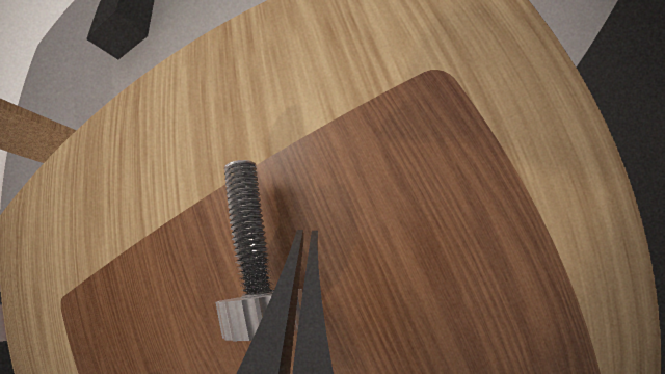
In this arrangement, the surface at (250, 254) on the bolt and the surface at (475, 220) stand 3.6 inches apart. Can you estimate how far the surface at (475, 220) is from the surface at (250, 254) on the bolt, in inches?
3.6 inches.
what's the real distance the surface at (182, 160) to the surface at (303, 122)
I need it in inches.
3.1 inches.
